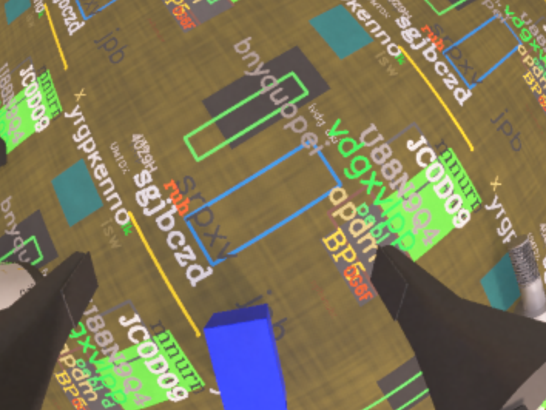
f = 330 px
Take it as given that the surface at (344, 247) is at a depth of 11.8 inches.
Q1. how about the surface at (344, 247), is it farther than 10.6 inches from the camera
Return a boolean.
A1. True

